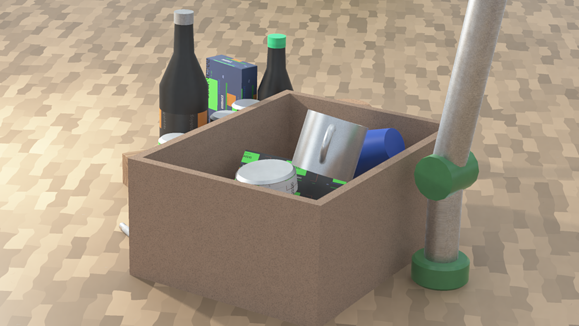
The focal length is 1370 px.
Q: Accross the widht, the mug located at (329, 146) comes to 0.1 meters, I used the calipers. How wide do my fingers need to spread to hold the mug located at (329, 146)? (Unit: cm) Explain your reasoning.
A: Real size = 10.0 cm (from the question)
No estimate is needed, so the answer is 10.0 cm.
